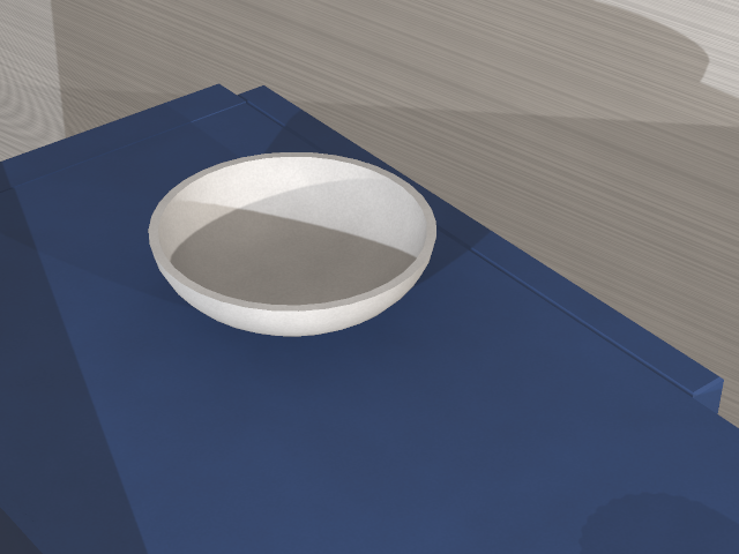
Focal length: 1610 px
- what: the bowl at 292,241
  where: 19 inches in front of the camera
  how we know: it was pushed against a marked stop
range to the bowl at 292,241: 19 inches.
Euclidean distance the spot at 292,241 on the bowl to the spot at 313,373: 2 inches.
